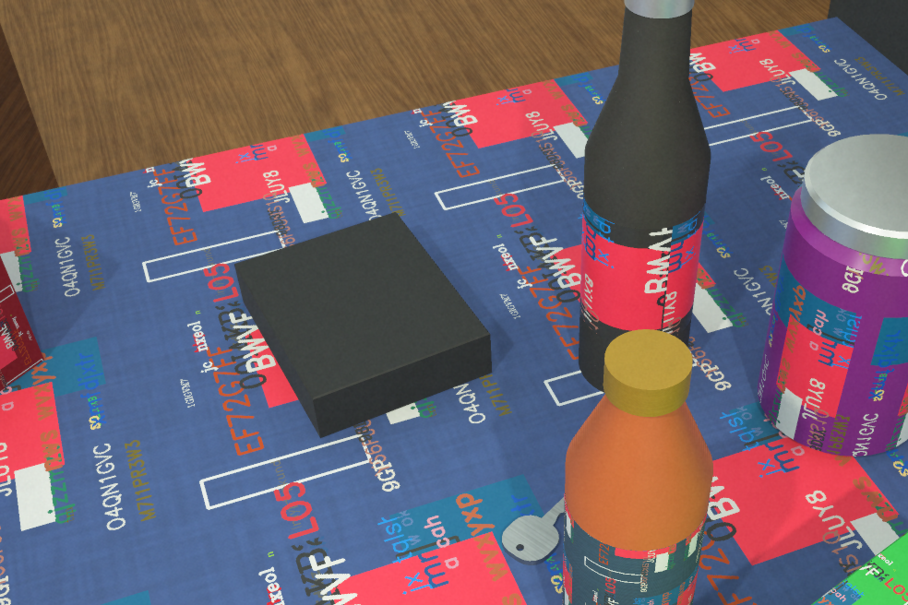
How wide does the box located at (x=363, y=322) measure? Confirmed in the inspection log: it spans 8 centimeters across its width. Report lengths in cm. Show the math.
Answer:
Real size = 8.0 cm (given)
Answer: 8.0 cm
